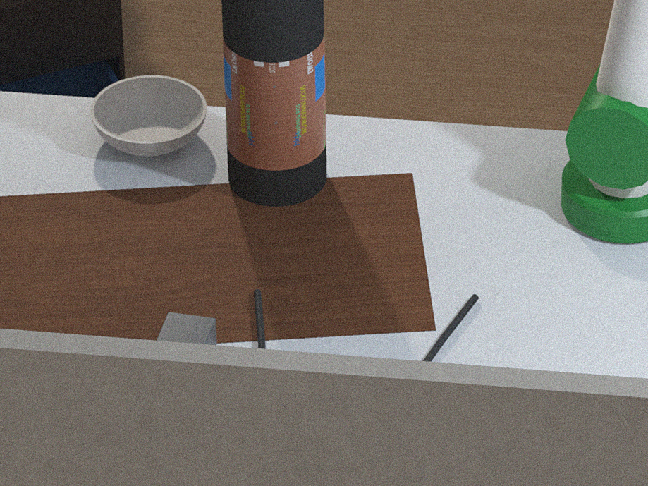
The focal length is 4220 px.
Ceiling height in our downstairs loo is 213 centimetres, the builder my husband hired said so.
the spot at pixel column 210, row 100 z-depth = 534 centimetres
